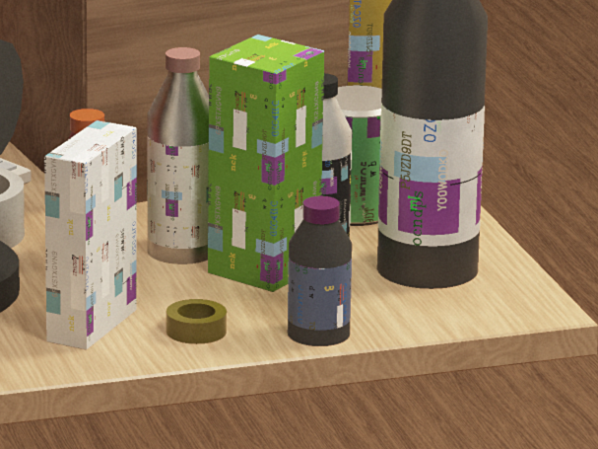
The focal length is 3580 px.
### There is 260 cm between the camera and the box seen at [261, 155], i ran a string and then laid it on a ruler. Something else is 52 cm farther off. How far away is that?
Going by the figure you gave, it's 312 cm.

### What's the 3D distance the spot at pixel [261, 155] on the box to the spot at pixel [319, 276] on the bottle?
Taking depth into account, the spot at pixel [261, 155] on the box and the spot at pixel [319, 276] on the bottle are 12 cm apart.

